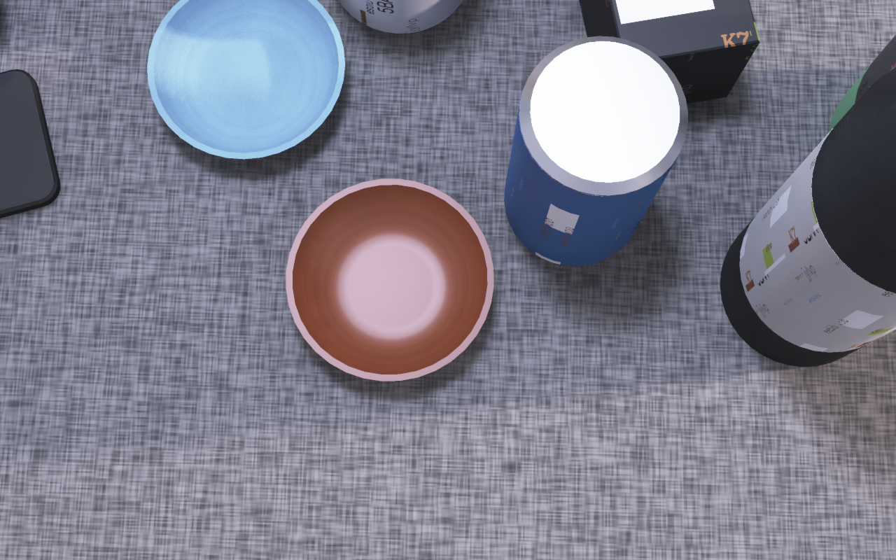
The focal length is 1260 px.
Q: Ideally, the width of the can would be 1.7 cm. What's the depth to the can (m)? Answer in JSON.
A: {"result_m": 0.484}
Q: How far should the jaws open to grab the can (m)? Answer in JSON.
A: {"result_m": 0.064}
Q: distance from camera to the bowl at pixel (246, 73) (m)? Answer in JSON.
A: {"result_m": 0.616}
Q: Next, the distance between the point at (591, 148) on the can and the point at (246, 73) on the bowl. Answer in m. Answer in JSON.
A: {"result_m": 0.209}
